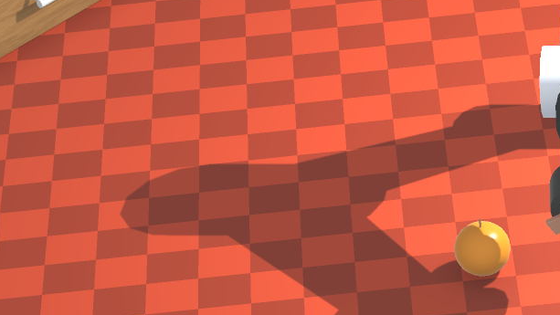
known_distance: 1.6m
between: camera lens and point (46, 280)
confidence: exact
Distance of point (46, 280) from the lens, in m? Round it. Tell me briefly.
1.6m.
